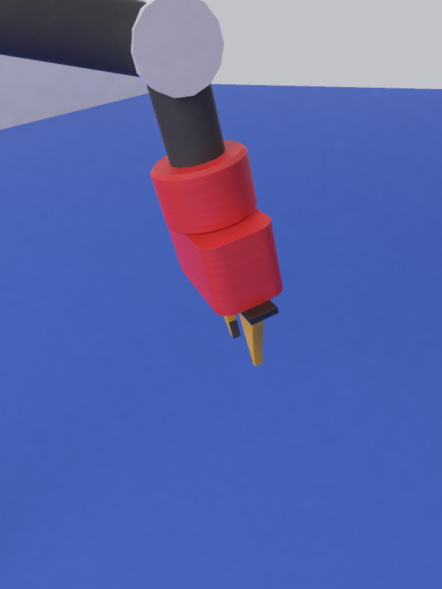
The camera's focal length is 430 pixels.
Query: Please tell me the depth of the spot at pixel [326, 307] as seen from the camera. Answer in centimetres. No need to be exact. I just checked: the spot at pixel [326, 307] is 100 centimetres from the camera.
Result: 100 centimetres.
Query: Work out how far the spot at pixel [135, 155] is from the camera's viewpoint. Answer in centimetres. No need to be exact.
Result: Approximately 219 centimetres.
